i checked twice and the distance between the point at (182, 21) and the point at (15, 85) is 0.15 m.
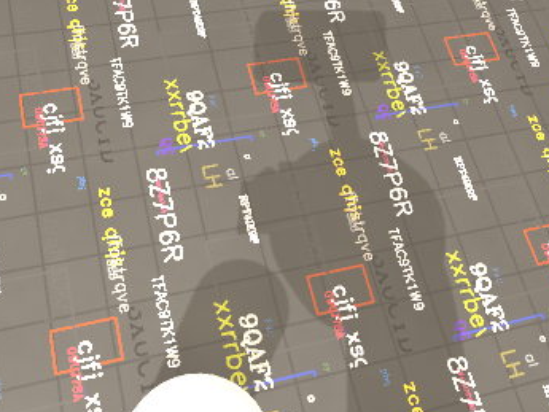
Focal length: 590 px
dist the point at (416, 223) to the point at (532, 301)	0.107 m
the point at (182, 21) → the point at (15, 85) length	0.15 m
